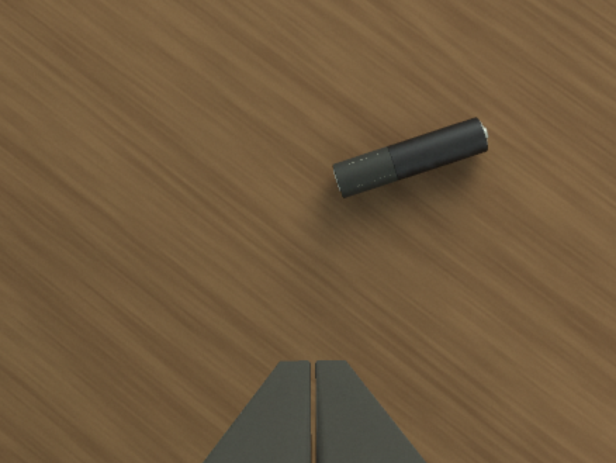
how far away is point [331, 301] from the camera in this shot 9 inches.
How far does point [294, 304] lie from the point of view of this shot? 9 inches.
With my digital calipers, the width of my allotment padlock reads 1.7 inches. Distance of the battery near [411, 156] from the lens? 8.5 inches.
